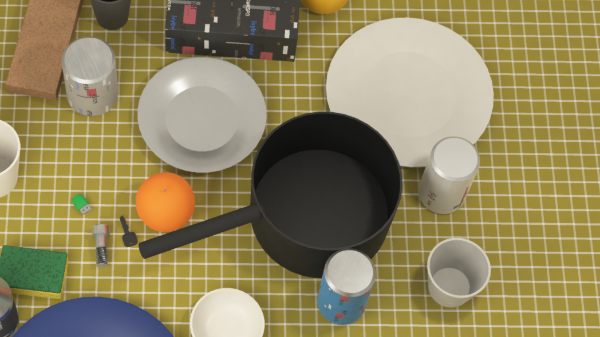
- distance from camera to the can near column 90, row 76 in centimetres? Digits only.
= 207
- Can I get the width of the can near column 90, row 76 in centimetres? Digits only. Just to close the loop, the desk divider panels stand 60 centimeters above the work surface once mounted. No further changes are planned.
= 7
